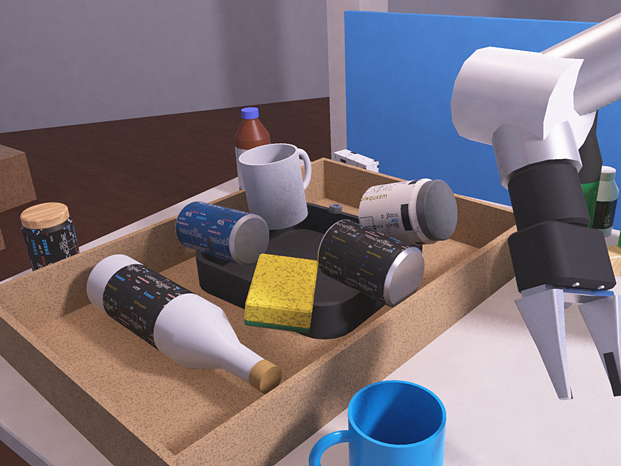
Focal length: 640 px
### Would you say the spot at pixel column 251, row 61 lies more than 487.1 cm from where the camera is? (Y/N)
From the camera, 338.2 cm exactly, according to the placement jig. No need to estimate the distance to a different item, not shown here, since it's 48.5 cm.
N

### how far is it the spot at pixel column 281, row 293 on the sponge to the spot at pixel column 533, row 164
25.1 cm

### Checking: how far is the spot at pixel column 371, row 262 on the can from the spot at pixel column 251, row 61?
297.6 cm

